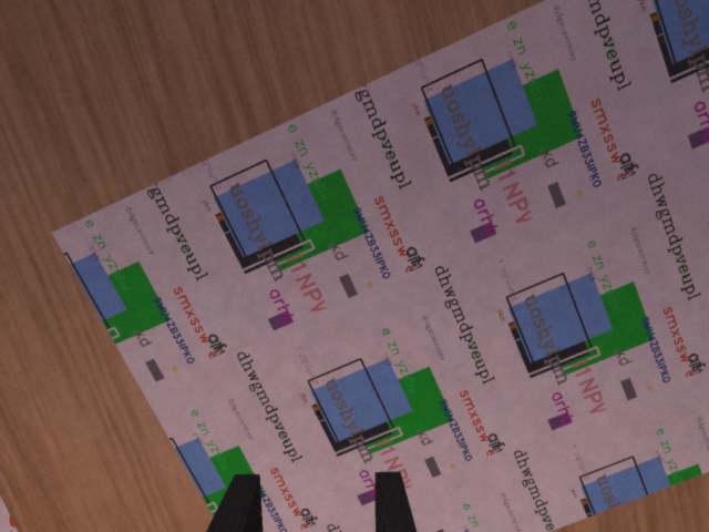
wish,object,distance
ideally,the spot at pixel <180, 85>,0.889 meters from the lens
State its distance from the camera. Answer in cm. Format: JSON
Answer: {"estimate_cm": 20.9}
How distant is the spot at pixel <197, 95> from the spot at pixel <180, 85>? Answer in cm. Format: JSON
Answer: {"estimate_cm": 0.7}
